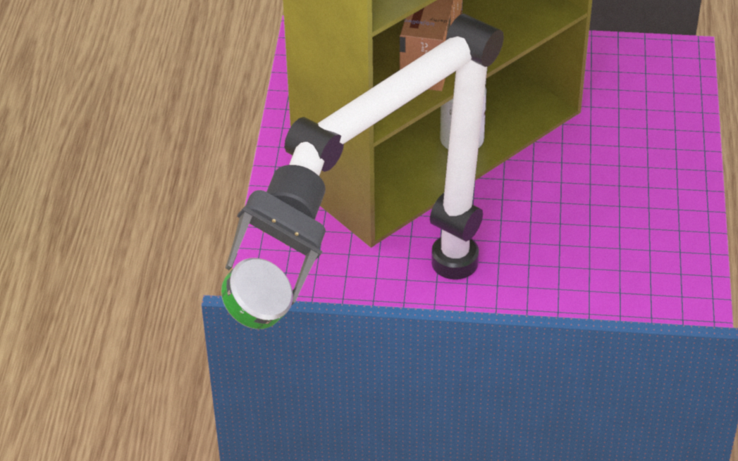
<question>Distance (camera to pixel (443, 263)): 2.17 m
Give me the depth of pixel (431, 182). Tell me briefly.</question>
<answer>That's 2.3 m.</answer>
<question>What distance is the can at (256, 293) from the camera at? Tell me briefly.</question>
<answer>1.78 m from the camera.</answer>
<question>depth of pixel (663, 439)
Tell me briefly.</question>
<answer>Depth: 2.14 m.</answer>
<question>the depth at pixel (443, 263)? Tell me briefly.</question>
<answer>It's 2.17 m, as stated.</answer>
